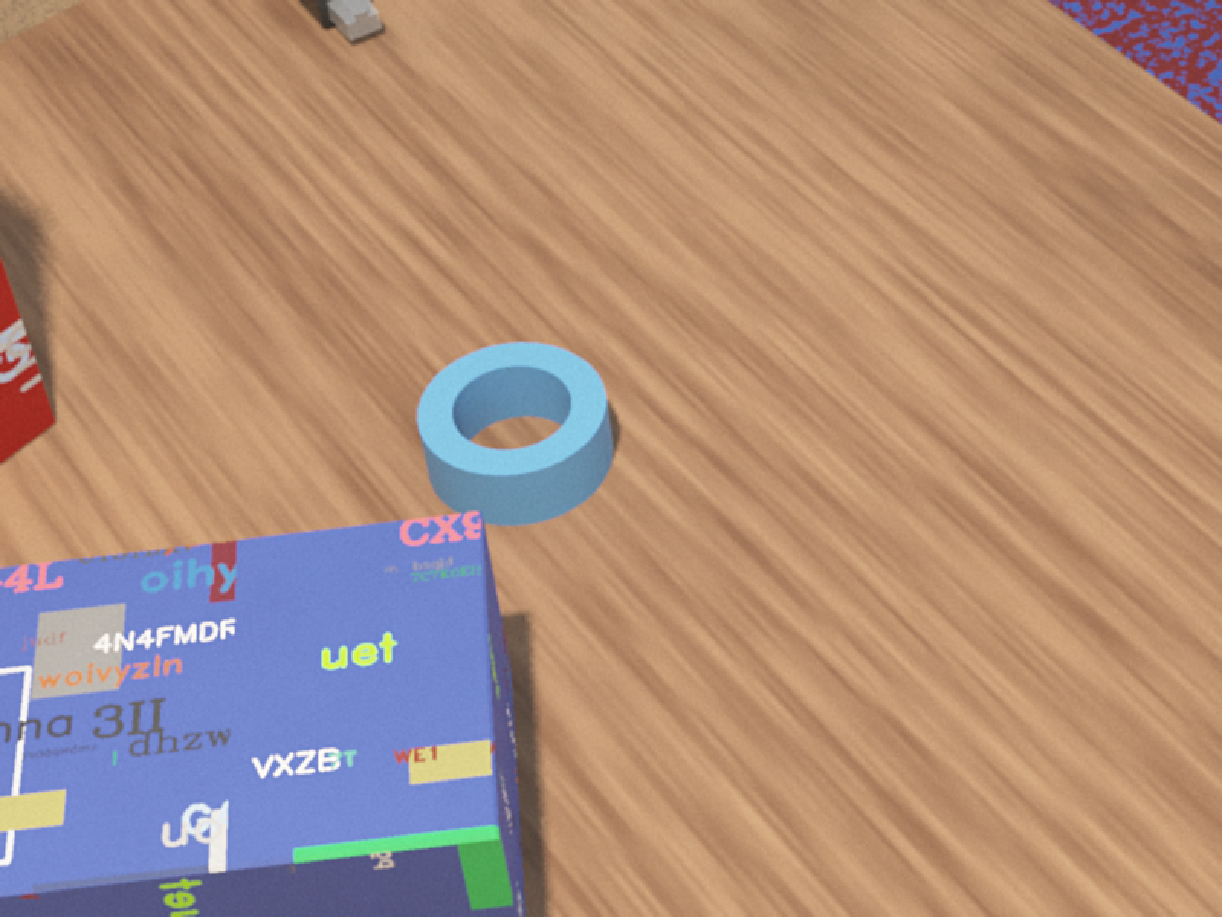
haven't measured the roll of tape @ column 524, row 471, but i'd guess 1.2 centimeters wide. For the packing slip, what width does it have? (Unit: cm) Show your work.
Depth ≈ 70.6 cm
Endpoints: (425, 452), (608, 415)
Size in pixels = √((608 − 425)² + (452 − 415)²) = 187 px
Focal length ≈ 2700 px
Real size = depth × size in pixels ÷ focal length = 70.6 × 187 ÷ 2700 = 4.9 cm
